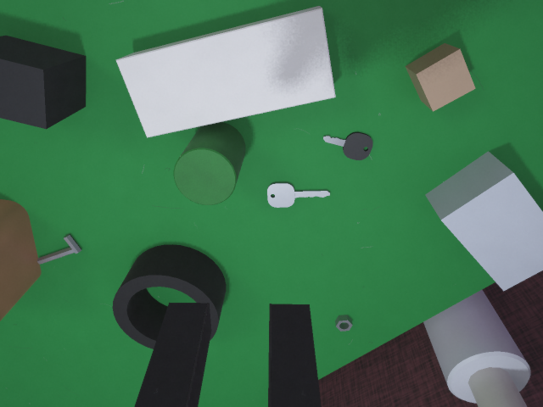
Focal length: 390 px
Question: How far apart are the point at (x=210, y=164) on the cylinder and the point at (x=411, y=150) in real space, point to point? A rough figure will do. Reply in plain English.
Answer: As the crow flies, the point at (x=210, y=164) on the cylinder to the point at (x=411, y=150) is 17 centimeters.

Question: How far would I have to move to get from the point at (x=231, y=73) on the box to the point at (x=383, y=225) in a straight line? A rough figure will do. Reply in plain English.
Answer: From the point at (x=231, y=73) on the box to the point at (x=383, y=225) it is 20 centimeters.

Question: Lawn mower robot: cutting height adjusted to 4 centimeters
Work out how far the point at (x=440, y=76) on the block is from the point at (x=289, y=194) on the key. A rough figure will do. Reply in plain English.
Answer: Measured in 3D, the distance from the point at (x=440, y=76) on the block to the point at (x=289, y=194) on the key is 15 centimeters.

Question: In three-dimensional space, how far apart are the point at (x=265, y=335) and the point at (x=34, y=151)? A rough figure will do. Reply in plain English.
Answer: Measured in 3D, the distance from the point at (x=265, y=335) to the point at (x=34, y=151) is 31 centimeters.

